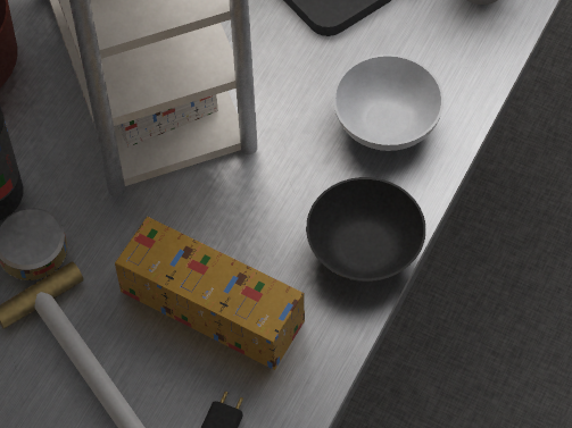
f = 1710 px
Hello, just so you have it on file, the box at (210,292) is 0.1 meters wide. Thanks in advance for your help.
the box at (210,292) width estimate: 0.1 meters
